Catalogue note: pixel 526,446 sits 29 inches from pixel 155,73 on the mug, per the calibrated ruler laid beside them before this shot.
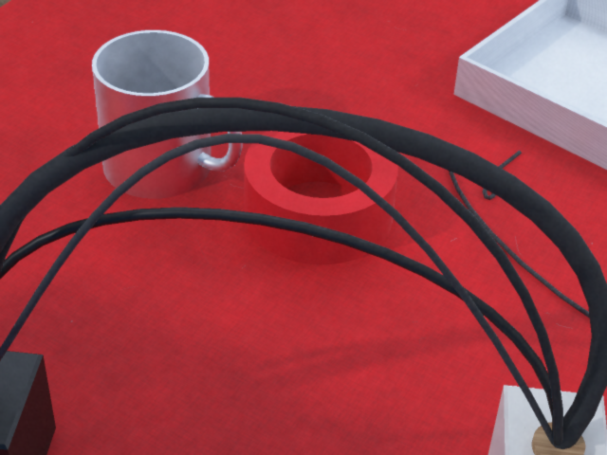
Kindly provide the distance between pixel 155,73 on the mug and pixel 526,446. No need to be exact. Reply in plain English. You said it's 29 inches.
